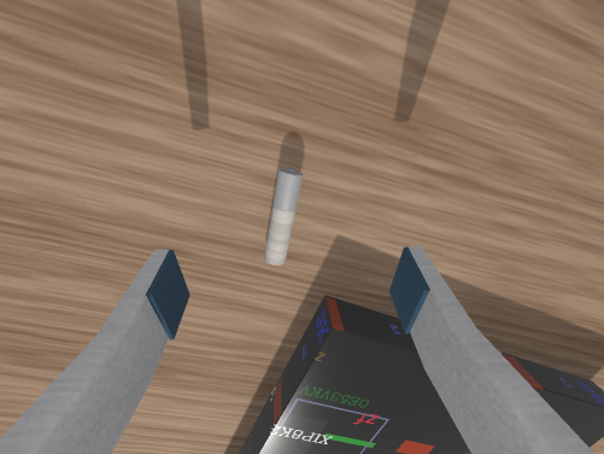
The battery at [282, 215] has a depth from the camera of 117 mm.
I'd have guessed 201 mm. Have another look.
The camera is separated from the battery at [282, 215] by 117 mm.
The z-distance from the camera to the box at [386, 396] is 146 mm.
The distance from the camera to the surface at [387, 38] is 103 mm.
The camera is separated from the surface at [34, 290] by 134 mm.
